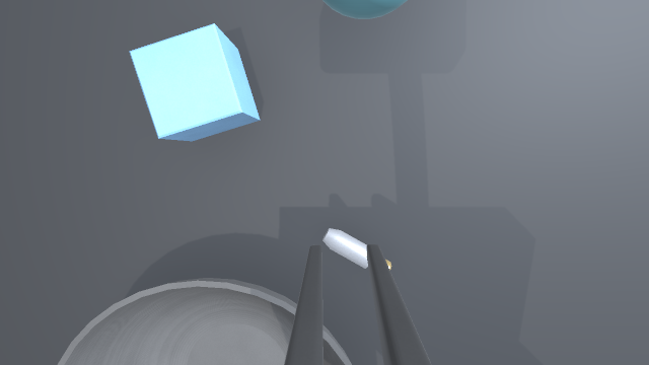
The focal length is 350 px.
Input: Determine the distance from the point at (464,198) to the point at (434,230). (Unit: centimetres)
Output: Approx. 2.8 centimetres.
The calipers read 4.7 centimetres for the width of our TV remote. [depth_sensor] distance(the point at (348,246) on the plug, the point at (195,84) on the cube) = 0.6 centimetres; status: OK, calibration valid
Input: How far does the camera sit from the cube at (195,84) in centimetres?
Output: Approx. 18 centimetres.
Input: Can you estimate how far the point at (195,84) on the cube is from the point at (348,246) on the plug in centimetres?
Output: Roughly 12.6 centimetres. The 0.6 centimetres figure must have the wrong number or unit.
